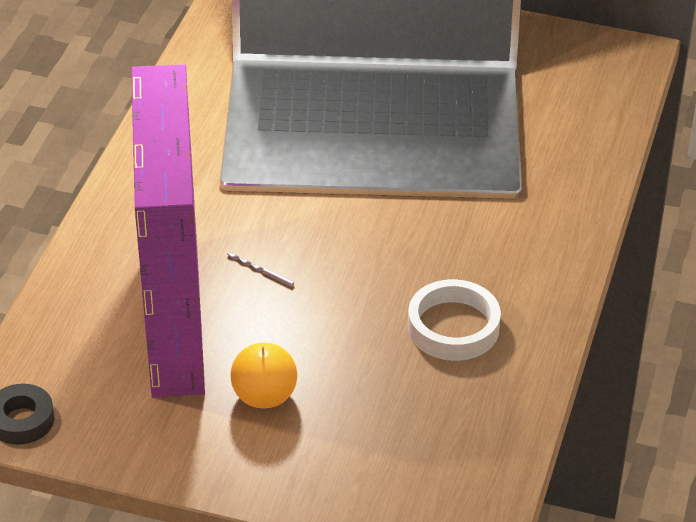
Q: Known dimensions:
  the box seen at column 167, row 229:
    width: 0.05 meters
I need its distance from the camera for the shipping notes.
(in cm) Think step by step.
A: Real size ≈ 5.0 cm (given)
Opposite edges: (136, 232), (195, 228)
Apparent size = sqrt((195 - 136)^2 + (232 - 228)^2) = 59 px
Focal length ≈ 2050 px
Depth = focal length * real size / apparent size = 2050 * 5.0 / 59 = 173.7 cm
